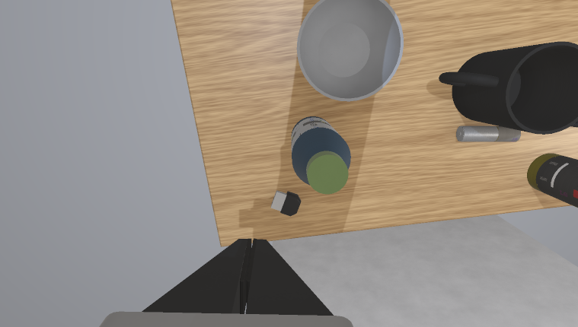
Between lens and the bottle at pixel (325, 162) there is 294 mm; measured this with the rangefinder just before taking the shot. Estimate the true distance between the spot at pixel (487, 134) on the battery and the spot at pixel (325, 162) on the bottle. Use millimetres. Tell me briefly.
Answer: Straight line: 311 mm.
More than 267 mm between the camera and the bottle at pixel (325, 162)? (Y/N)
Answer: Y.
